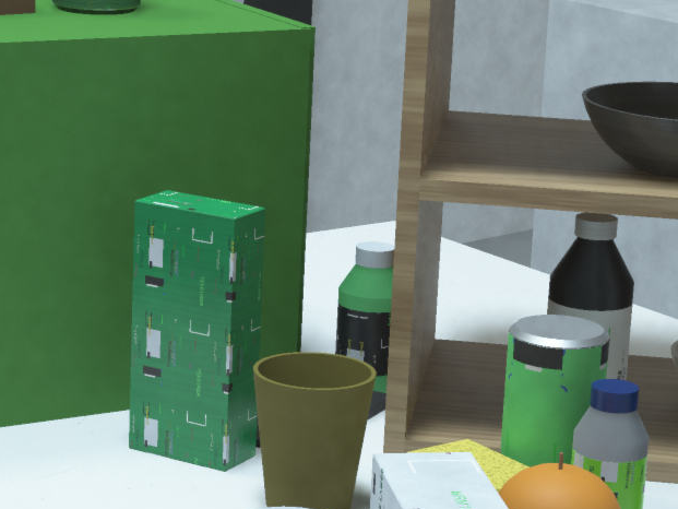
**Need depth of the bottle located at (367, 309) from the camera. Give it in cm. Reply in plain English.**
The distance from the camera to the bottle located at (367, 309) is 170 cm.

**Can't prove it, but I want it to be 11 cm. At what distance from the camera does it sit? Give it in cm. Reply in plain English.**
Measured from the camera, the bottle located at (367, 309) is 170 cm away.

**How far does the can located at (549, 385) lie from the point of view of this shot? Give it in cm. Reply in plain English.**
Relative to the camera, the can located at (549, 385) sits at a depth of 146 cm.

